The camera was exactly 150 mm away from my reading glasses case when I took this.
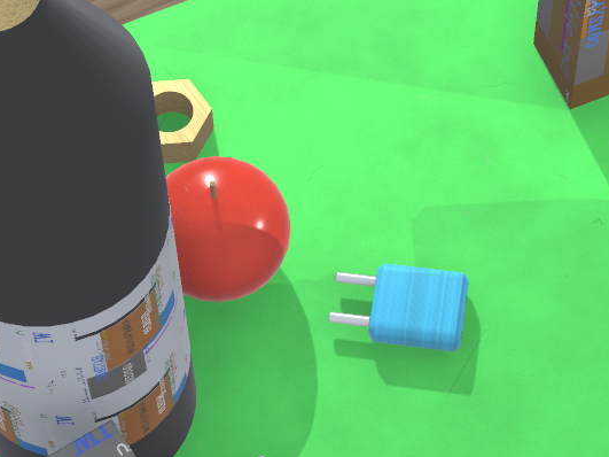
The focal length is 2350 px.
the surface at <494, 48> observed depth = 1051 mm
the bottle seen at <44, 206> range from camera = 746 mm
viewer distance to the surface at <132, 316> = 835 mm
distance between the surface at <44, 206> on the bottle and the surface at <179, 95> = 285 mm
